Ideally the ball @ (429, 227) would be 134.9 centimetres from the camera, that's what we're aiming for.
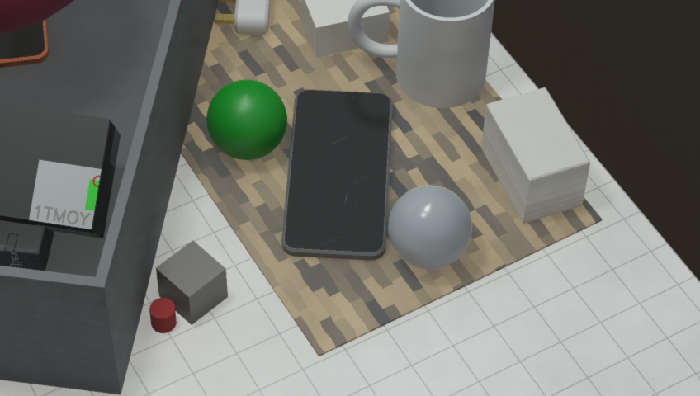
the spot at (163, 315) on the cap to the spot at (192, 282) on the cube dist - 2.9 centimetres
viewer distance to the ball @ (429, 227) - 119.1 centimetres
